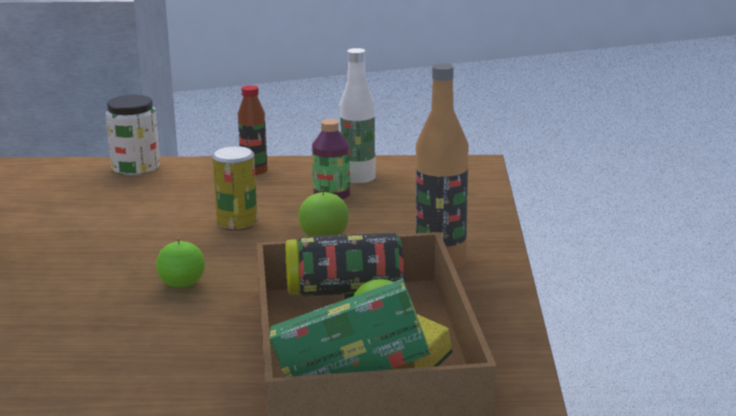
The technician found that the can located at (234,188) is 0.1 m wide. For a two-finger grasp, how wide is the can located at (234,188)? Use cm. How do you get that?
True span ≈ 10.0 cm (from the question)
No estimate is needed, so the answer is 10.0 cm.
